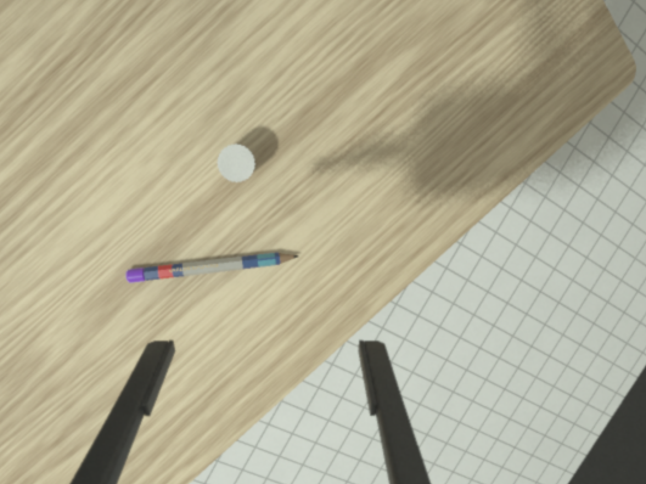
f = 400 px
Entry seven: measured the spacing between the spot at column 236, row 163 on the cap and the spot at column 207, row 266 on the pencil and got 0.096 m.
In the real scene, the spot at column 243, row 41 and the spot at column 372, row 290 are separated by 0.247 m, point to point.
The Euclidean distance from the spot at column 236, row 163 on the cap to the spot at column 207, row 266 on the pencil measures 0.096 m.
